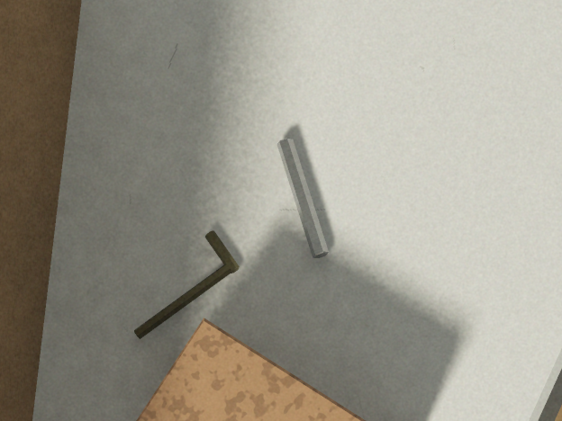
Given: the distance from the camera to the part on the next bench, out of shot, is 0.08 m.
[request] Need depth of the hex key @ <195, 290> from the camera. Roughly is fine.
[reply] Roughly 0.7 m.
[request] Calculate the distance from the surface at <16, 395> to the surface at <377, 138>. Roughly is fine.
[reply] Roughly 0.13 m.
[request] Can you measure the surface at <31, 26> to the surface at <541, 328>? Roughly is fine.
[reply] Roughly 0.17 m.
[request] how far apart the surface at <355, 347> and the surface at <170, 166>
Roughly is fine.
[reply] Roughly 0.08 m.
